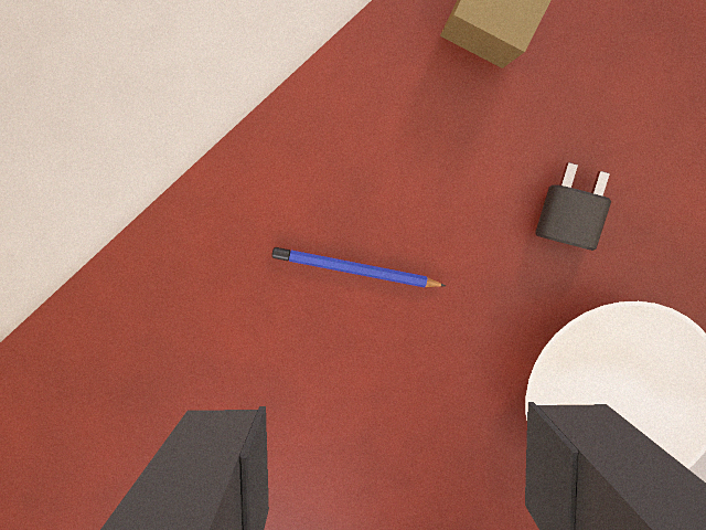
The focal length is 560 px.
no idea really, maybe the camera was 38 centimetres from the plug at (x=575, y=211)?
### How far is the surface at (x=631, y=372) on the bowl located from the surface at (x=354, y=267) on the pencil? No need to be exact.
21 centimetres

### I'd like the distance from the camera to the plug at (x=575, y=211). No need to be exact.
36 centimetres

